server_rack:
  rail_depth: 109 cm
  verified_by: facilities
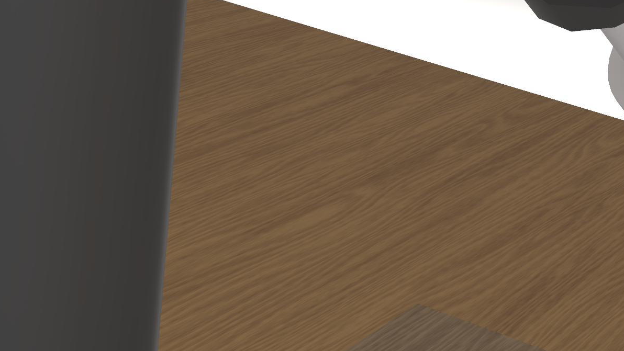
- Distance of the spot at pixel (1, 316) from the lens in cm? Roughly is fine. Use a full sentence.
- In camera coordinates, the spot at pixel (1, 316) has a depth of 60 cm.
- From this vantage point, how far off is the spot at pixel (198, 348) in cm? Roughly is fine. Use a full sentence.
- Relative to the camera, the spot at pixel (198, 348) sits at a depth of 308 cm.
